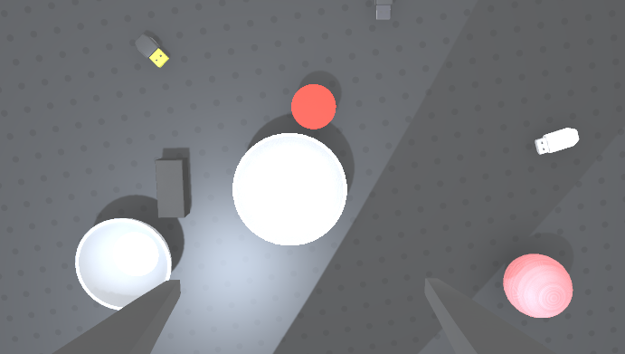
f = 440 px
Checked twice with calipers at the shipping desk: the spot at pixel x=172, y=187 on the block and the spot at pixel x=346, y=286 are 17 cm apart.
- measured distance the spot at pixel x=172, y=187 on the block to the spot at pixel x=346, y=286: 17 cm
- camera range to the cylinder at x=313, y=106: 34.5 cm
